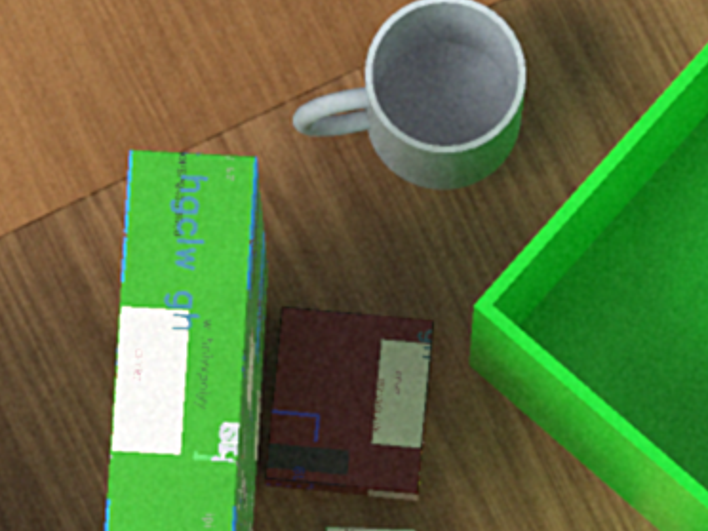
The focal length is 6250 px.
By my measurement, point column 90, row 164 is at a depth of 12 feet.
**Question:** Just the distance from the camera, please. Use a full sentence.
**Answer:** Measured from the camera, point column 90, row 164 is 12 feet away.

